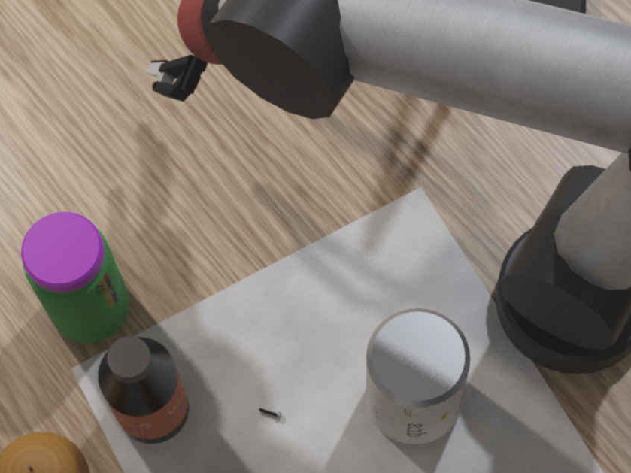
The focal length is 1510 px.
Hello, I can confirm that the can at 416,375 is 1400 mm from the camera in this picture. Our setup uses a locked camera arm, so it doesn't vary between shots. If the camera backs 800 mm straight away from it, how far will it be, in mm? 2200 mm
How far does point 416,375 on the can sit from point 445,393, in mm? 32 mm
